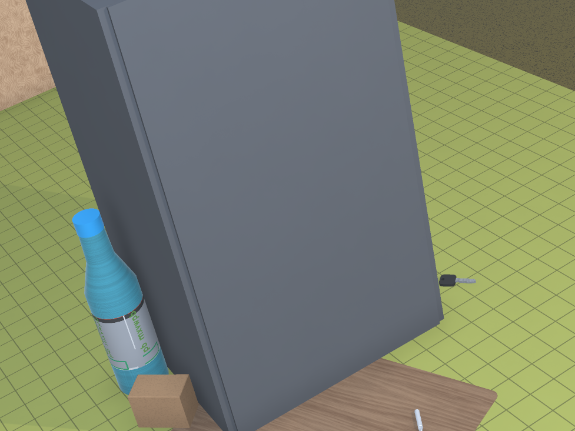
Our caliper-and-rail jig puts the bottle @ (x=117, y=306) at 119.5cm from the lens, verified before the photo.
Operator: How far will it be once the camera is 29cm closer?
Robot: 90.5cm
